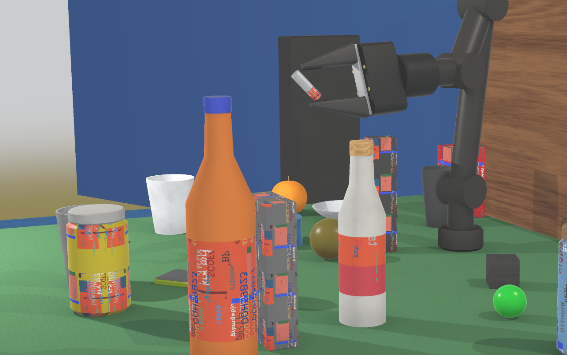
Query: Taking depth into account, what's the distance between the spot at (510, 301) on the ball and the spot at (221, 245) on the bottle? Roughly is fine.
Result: around 41 centimetres
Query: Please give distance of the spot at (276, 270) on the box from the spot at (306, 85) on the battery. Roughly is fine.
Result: around 37 centimetres
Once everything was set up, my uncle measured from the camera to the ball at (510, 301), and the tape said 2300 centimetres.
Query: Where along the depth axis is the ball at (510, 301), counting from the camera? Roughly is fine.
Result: 2300 centimetres can't be right. It looks like about 125 centimetres.
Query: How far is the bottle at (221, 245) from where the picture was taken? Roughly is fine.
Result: around 105 centimetres
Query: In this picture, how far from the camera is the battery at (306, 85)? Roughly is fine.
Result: around 143 centimetres
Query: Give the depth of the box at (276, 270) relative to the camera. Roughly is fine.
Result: around 115 centimetres
